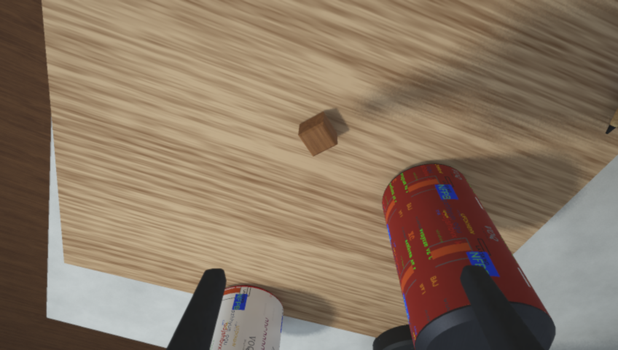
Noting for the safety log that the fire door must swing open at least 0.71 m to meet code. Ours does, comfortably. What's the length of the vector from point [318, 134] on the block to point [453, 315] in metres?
0.125
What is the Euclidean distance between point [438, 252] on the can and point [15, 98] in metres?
1.381
